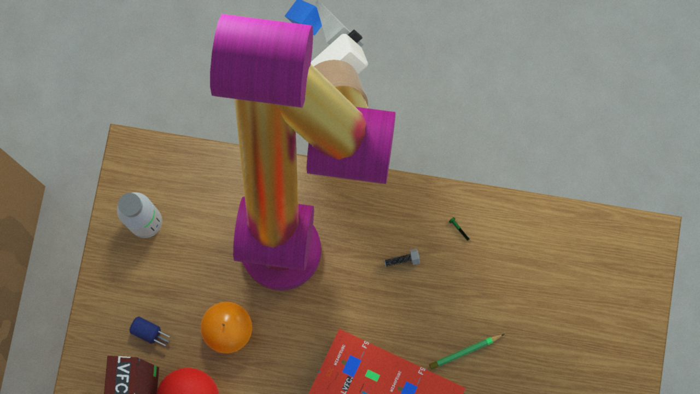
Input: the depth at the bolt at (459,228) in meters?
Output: 1.8 m
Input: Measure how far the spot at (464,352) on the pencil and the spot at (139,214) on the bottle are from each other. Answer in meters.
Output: 0.5 m
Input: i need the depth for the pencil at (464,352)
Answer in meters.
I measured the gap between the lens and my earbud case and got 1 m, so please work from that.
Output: 1.8 m
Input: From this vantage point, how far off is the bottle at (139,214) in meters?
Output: 1.7 m
